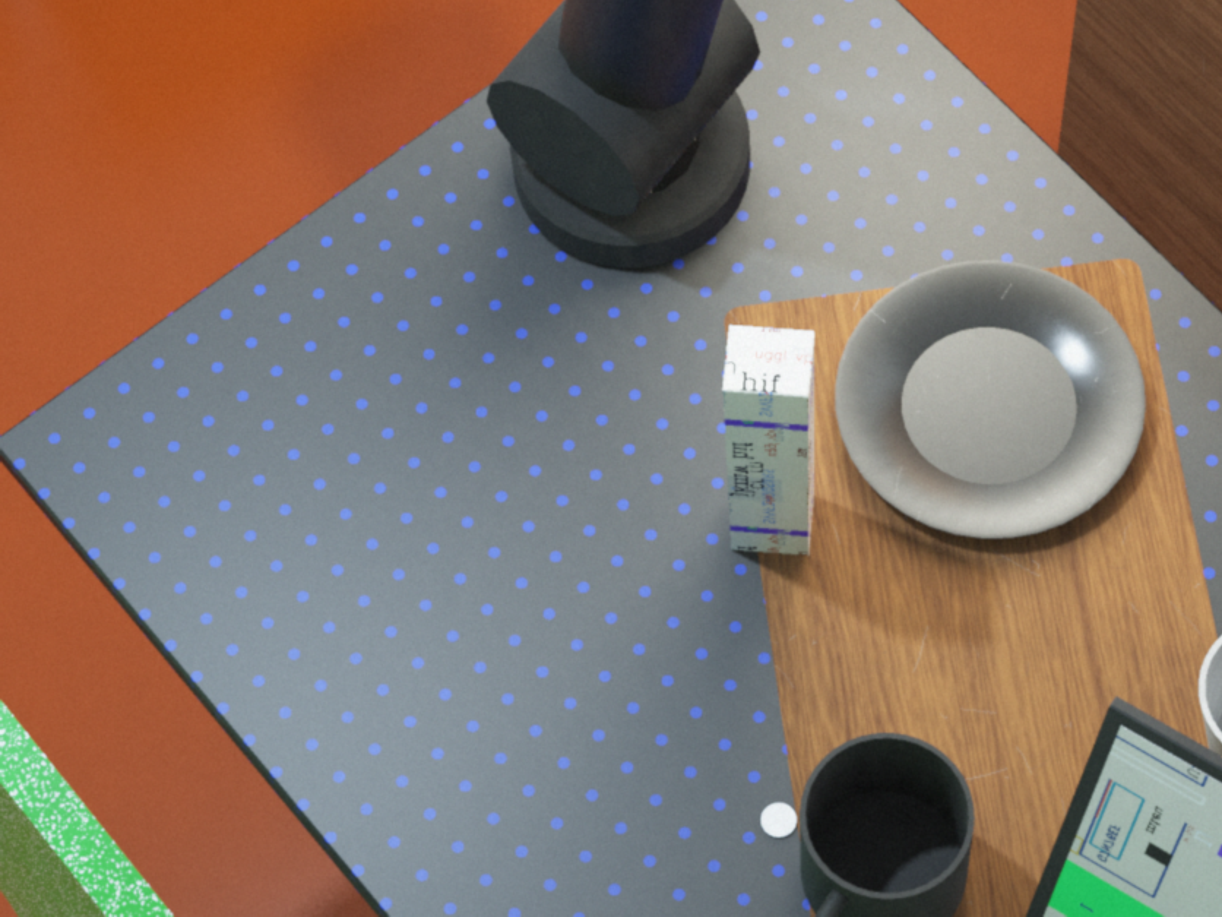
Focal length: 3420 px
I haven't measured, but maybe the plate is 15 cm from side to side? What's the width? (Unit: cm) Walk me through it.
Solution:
Distance from the camera ≈ 194.8 cm
Edge pixels: (836, 399), (1145, 399)
Size in the image = 1145 - 836 = 309 px
Actual size = distance from the camera · size in the image / focal length = 194.8 · 309 / 3420 = 17.6 cm
